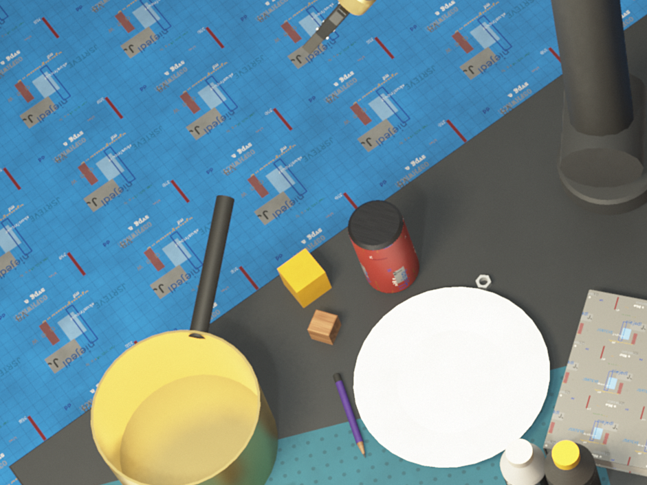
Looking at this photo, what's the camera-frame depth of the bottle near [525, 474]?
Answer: about 338cm
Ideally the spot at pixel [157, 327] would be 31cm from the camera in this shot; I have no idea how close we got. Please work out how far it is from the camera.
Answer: about 439cm
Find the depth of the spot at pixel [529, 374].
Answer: about 352cm
